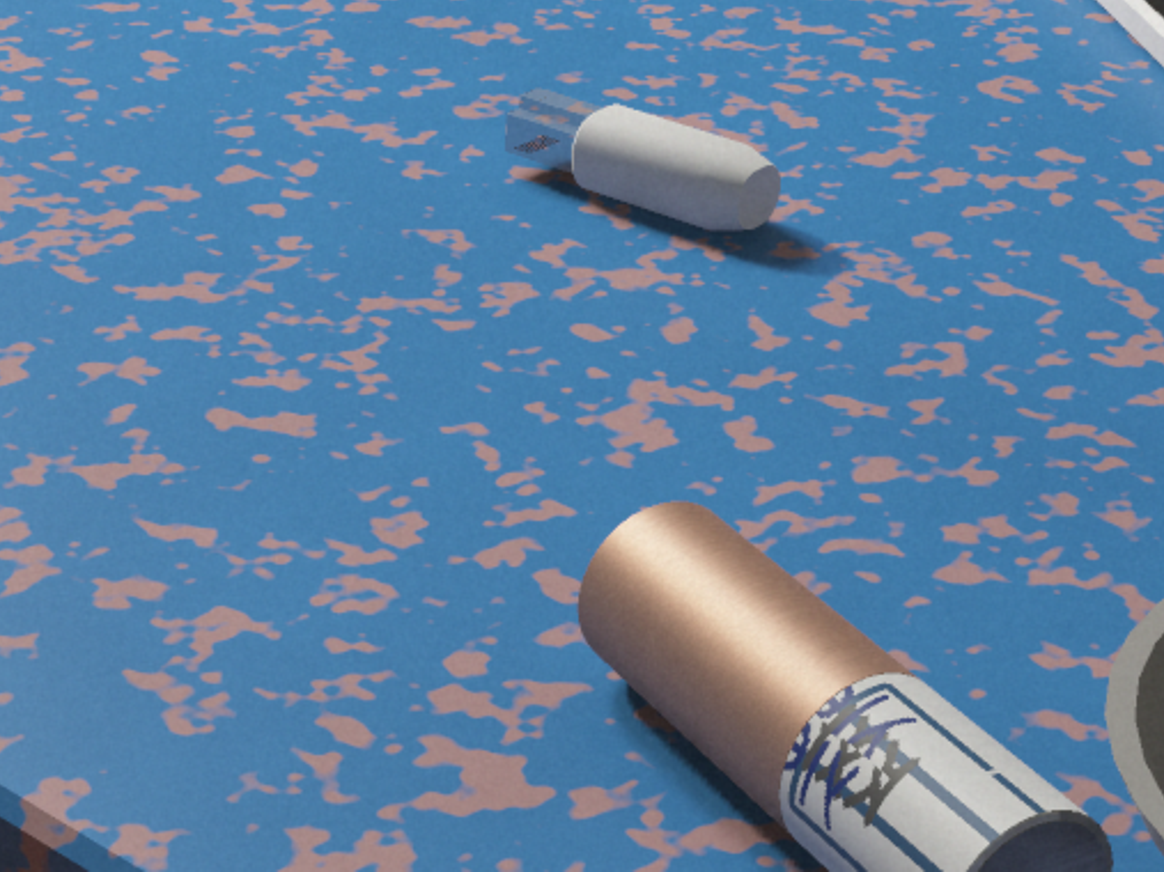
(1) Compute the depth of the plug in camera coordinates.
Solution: 0.469 meters
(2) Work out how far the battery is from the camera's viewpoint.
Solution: 0.307 meters
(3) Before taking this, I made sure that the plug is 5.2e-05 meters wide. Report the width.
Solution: That 5.2e-05 meters doesn't fit this picture. I'd estimate 0.014 meters.
